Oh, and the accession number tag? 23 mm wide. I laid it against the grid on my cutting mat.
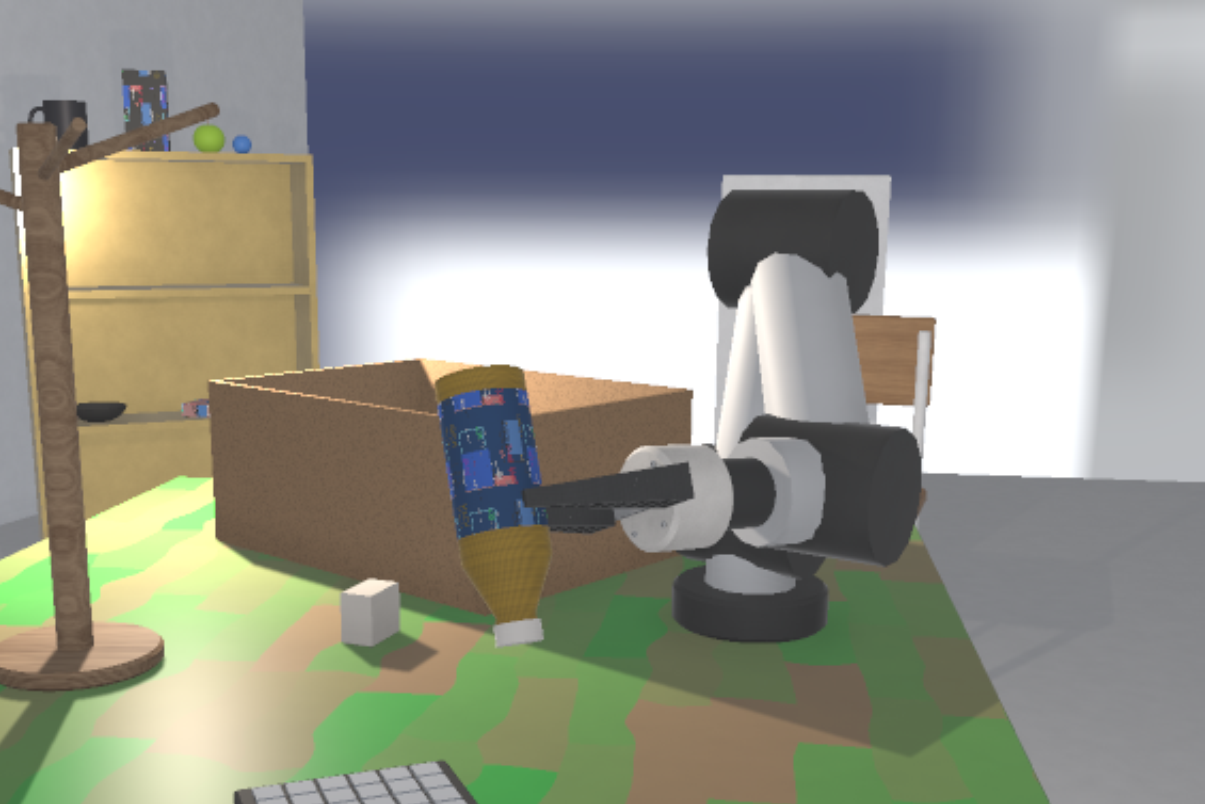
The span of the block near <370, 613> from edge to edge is 47 mm.
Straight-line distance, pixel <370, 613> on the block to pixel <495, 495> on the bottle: 297 mm.
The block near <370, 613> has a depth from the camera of 1085 mm.
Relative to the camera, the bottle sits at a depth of 827 mm.
